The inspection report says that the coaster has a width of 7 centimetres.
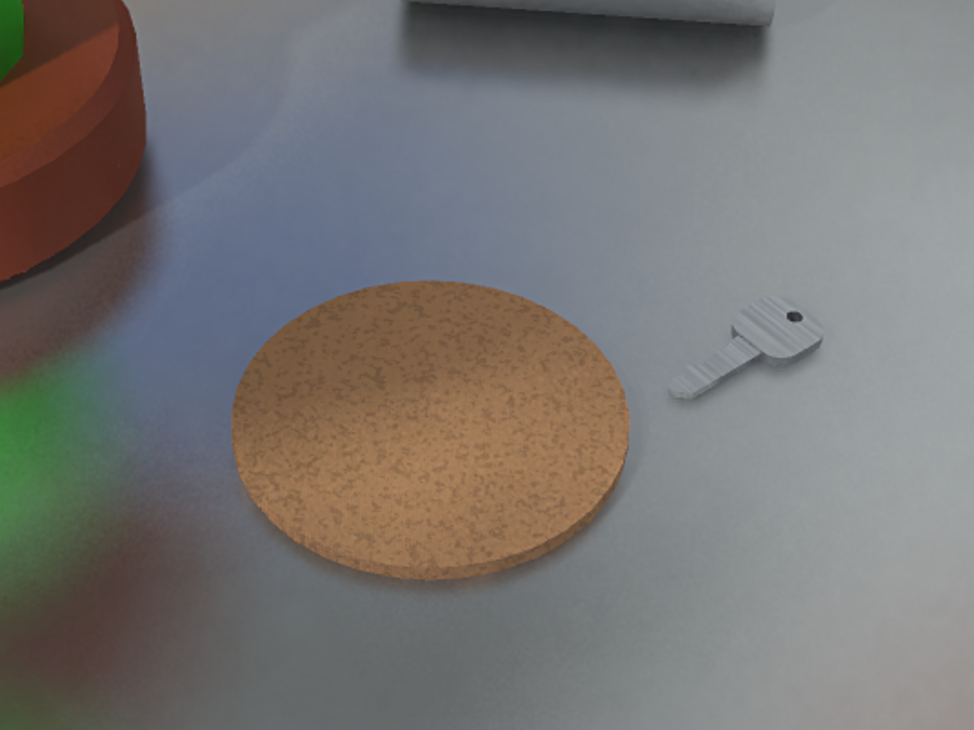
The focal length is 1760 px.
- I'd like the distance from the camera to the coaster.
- 31.1 centimetres
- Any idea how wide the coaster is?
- 7 centimetres
